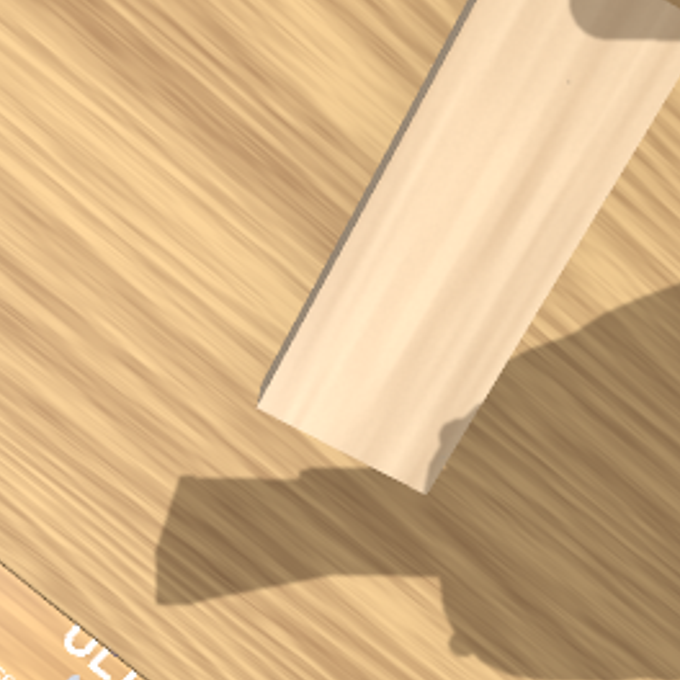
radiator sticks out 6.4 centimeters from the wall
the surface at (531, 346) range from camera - 15.4 centimeters
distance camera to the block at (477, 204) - 13.2 centimeters
